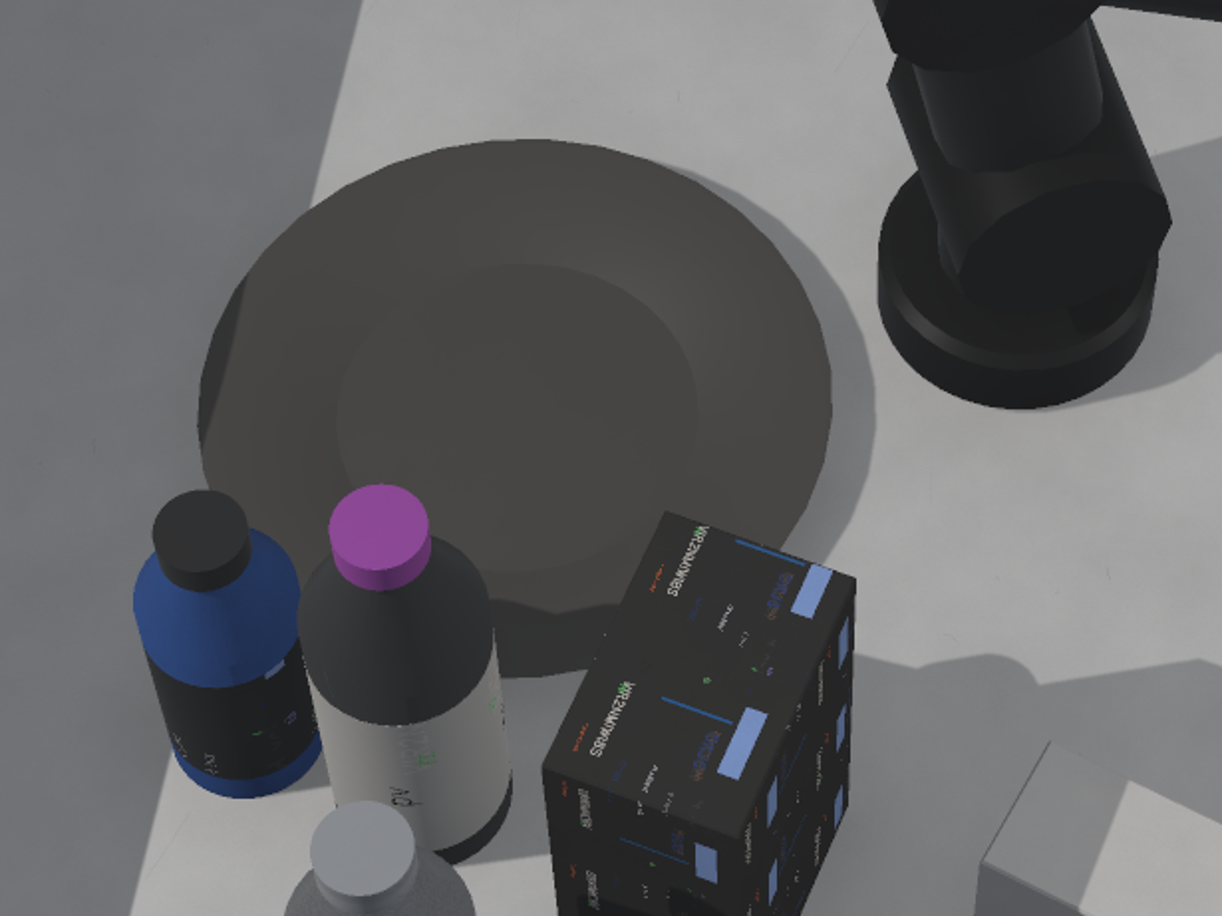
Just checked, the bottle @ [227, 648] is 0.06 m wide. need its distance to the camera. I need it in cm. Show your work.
Real span = 6.0 cm, as given
Endpoints: (150, 663), (297, 626)
Apparent span = sqrt((297 - 150)**2 + (663 - 626)**2) = 152 px
Focal length ~ 3930 px
Depth = focal length * real span / apparent span = 3930 * 6.0 / 152 = 155.1 cm
